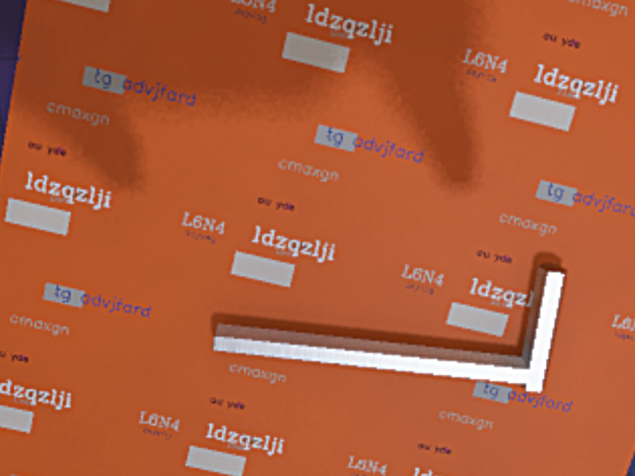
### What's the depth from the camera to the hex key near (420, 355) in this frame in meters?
Approximately 0.204 m

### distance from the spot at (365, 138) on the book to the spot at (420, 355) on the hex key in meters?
Approximately 0.054 m

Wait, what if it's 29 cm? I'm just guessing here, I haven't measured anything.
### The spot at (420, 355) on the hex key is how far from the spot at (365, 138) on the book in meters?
Approximately 0.054 m

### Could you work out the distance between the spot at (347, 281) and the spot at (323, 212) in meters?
Approximately 0.018 m

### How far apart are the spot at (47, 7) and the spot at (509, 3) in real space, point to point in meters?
Approximately 0.101 m

